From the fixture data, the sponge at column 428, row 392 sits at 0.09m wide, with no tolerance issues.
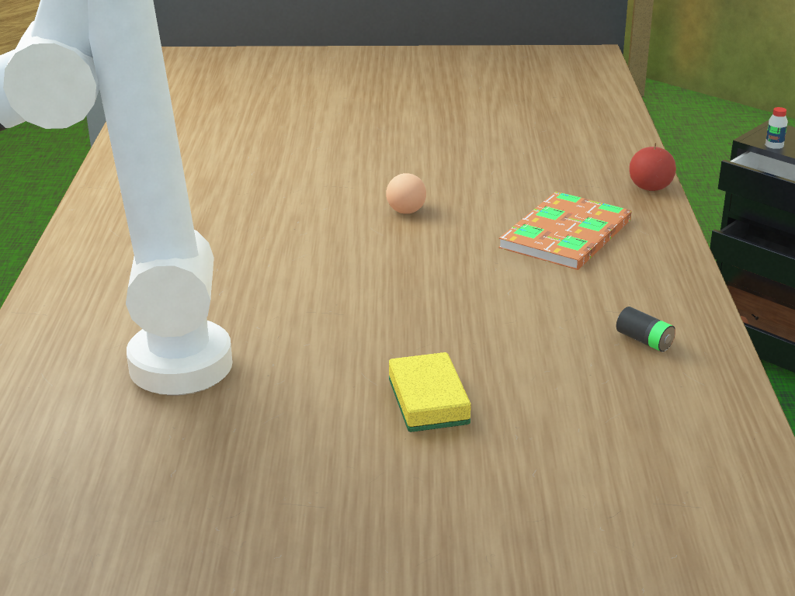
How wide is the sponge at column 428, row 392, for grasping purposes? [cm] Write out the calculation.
Physical span = 9.0 cm (from the question)
There's nothing to calculate: the width is 9.0 cm.
